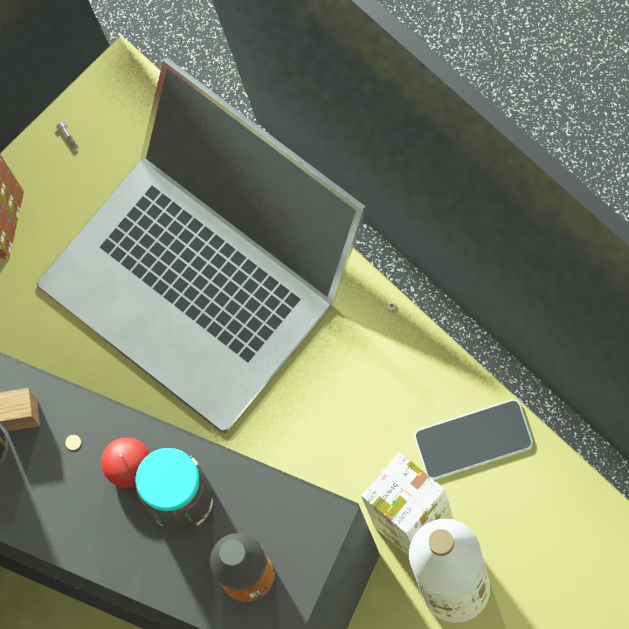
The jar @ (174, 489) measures 0.08 meters across.
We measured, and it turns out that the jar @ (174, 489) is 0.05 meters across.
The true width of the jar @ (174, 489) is 0.05 meters.
